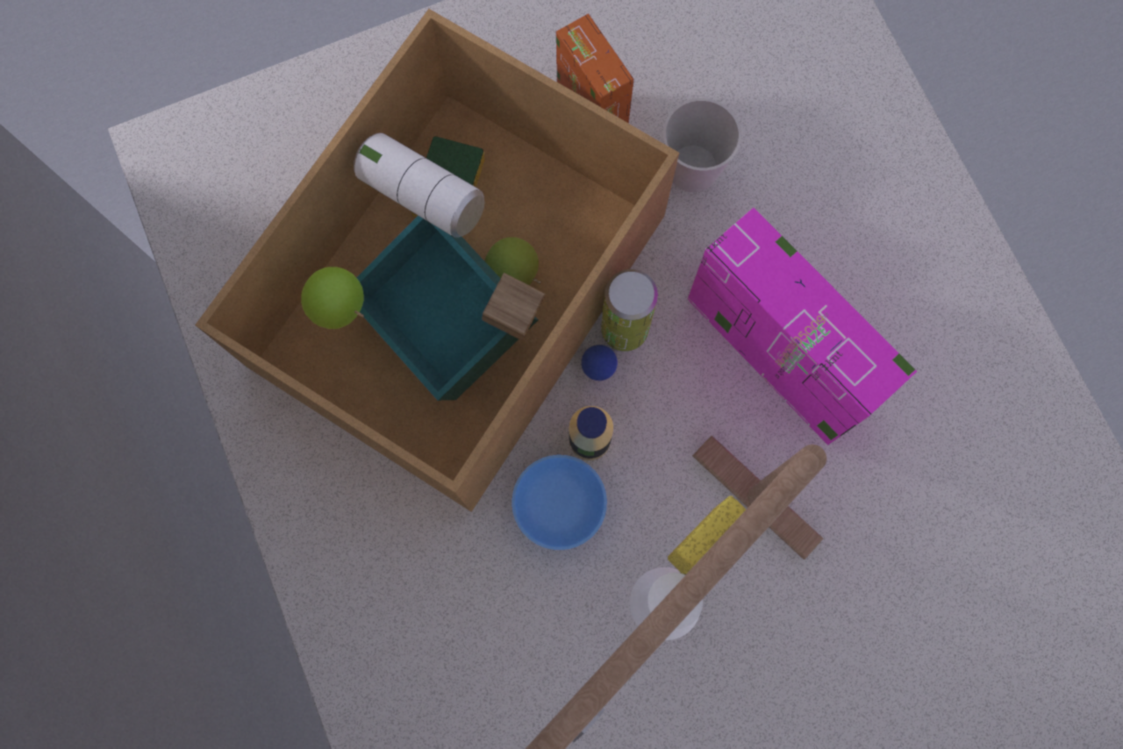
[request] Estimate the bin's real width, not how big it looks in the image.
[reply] About 16.5 centimeters
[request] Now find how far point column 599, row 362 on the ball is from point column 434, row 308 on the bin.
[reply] About 18.9 centimeters
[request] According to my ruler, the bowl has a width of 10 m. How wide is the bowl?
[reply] 10 m can't be right. It looks like about 10 centimeters.
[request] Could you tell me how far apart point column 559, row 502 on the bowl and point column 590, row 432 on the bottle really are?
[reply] About 12.3 centimeters
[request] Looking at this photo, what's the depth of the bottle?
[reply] About 107 centimeters
